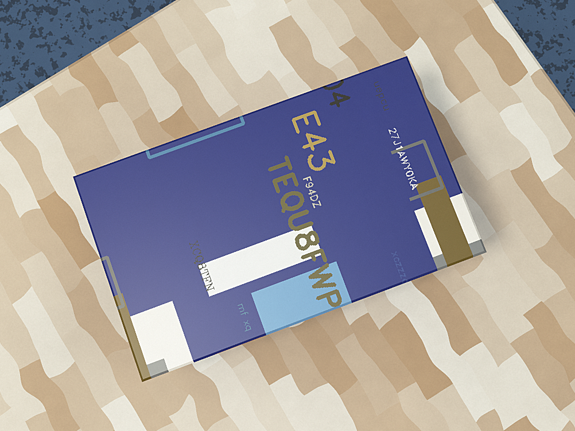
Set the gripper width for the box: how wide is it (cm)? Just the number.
8
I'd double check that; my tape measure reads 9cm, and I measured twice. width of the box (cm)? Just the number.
9
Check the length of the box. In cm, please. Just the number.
15
